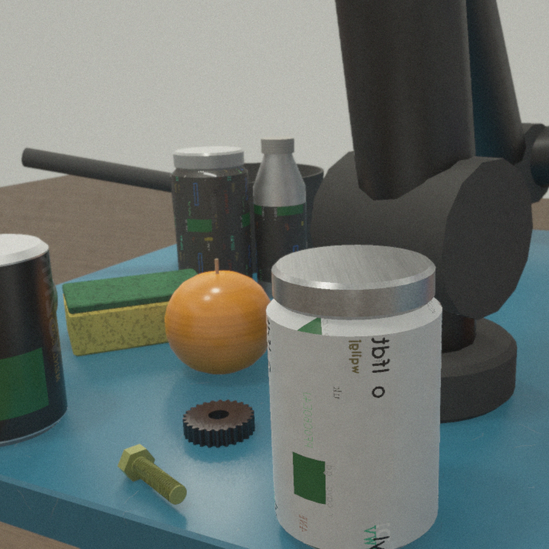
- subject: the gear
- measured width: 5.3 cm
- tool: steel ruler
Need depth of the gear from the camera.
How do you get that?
True size ≈ 5.3 cm, as given
Endpoints: (183, 426), (254, 421)
Apparent size = √((254 − 183)² + (426 − 421)²) = 71 px
Focal length ≈ 760 px
Distance from the camera = focal length × true size ÷ apparent size = 760 × 5.3 ÷ 71 = 56.7 cm
